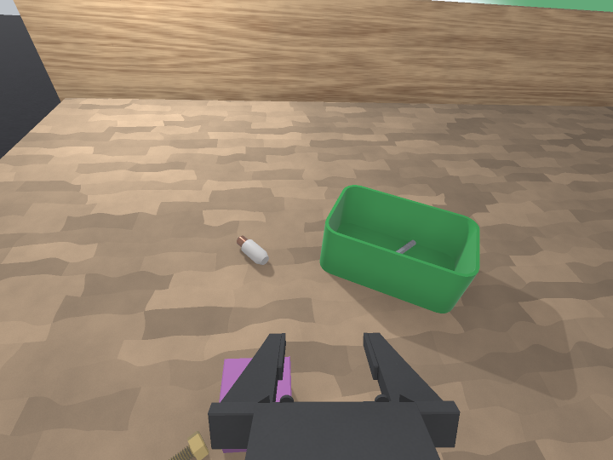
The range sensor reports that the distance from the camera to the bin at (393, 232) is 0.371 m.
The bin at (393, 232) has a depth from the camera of 0.371 m.
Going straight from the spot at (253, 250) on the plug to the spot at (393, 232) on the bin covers 0.165 m.
